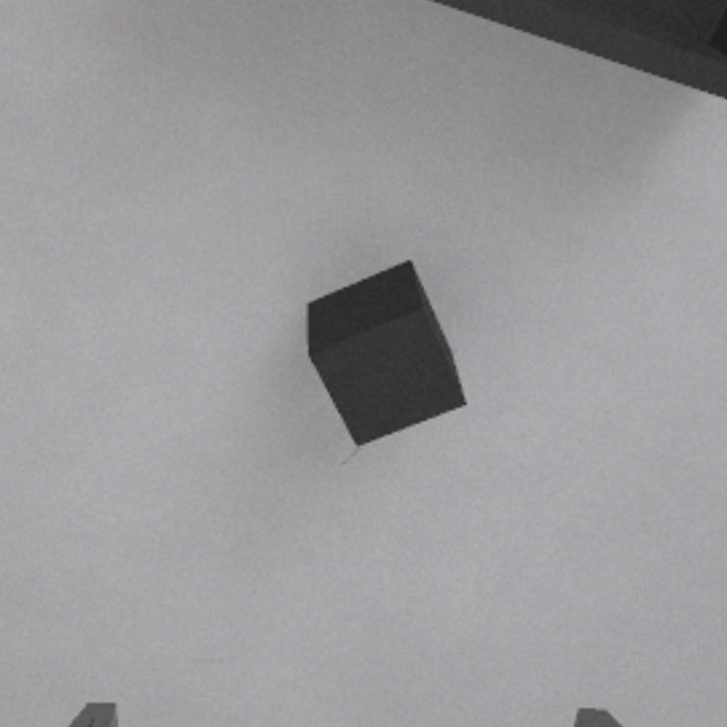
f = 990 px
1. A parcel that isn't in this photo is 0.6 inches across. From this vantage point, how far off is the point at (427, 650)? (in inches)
12.4 inches
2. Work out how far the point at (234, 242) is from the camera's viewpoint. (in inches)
9.6 inches
